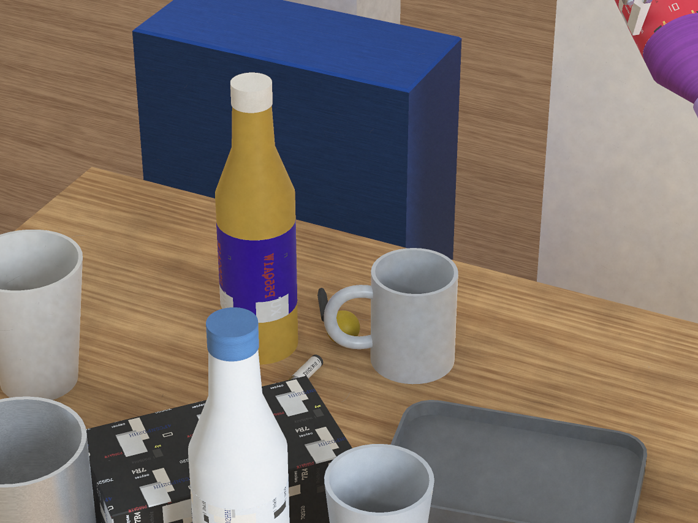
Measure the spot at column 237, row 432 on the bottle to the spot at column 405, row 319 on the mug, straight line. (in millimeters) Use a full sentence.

The segment joining the spot at column 237, row 432 on the bottle and the spot at column 405, row 319 on the mug has a length of 304 millimeters.

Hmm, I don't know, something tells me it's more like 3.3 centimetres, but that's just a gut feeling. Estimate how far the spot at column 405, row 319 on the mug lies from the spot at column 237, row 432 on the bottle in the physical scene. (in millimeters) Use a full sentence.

Measured in 3D, the distance from the spot at column 237, row 432 on the bottle to the spot at column 405, row 319 on the mug is 304 millimeters.

